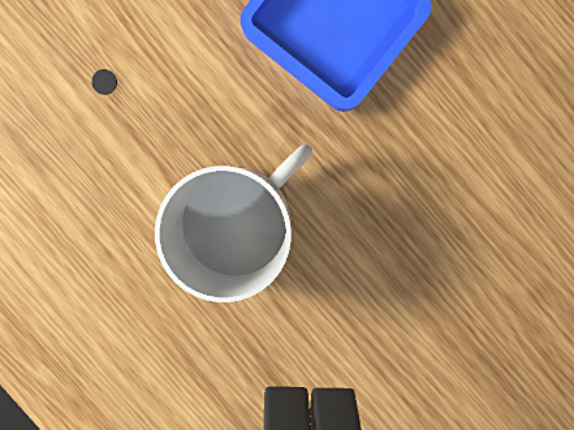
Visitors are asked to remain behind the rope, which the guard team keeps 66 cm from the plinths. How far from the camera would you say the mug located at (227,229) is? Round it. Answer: 44 cm
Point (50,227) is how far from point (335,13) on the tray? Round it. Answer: 27 cm
